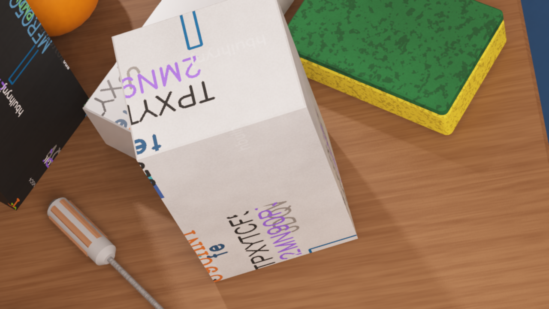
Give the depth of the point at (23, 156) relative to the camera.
Around 73.6 cm.
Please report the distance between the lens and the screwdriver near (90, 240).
About 71.9 cm.
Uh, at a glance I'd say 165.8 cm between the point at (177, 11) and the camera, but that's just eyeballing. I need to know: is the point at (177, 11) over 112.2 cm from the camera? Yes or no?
No
